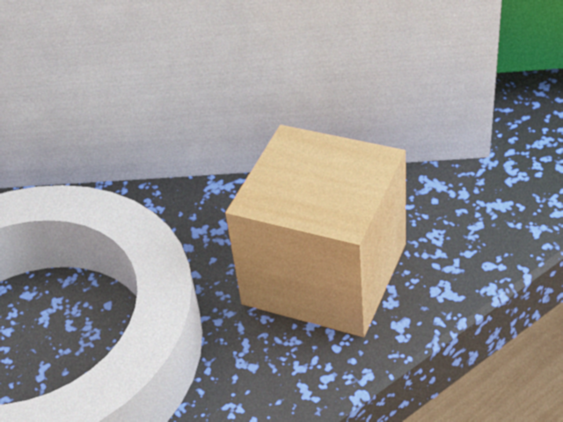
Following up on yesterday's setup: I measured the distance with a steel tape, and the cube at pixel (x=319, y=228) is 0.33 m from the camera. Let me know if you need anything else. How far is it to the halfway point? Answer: 0.165 m
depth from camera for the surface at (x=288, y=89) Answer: ~0.391 m
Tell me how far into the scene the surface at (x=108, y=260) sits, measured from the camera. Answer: ~0.379 m
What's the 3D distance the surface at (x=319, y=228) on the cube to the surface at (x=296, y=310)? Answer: ~0.044 m
